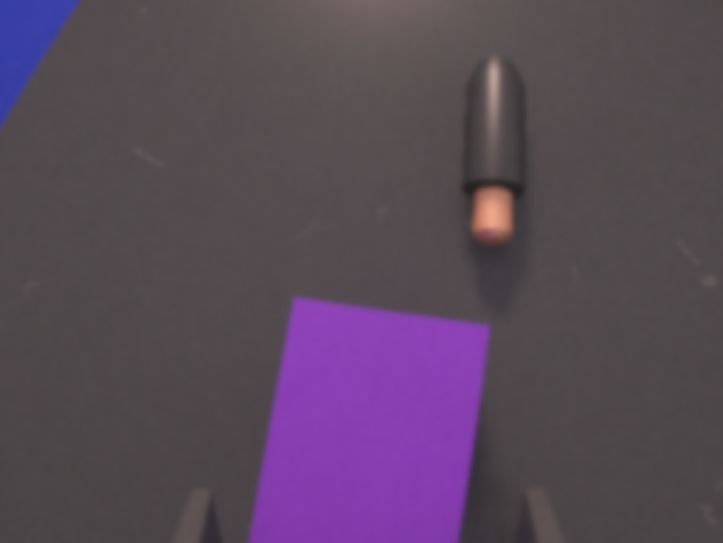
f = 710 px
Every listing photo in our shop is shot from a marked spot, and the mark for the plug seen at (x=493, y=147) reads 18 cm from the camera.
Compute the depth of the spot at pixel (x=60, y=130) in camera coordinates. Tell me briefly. The depth of the spot at pixel (x=60, y=130) is 21.3 cm.
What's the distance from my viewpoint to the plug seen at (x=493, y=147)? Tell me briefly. The plug seen at (x=493, y=147) sits 18 cm from the camera.
